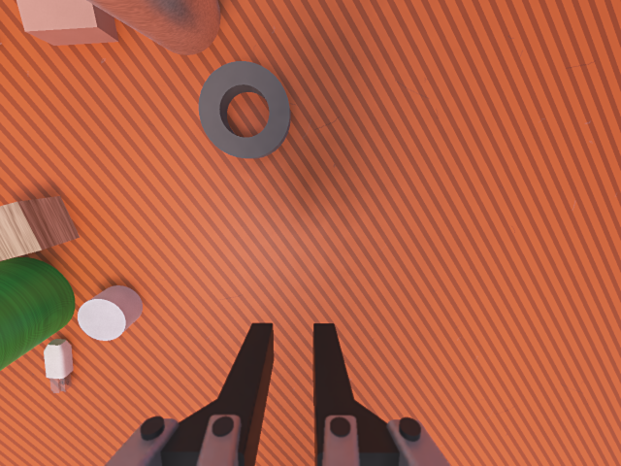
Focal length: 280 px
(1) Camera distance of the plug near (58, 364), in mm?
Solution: 230
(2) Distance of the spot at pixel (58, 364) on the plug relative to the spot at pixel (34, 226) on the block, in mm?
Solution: 122
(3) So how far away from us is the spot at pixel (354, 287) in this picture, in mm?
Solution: 236
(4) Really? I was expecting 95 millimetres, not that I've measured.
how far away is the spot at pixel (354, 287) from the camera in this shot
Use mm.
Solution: 236
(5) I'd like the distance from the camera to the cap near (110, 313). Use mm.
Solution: 208
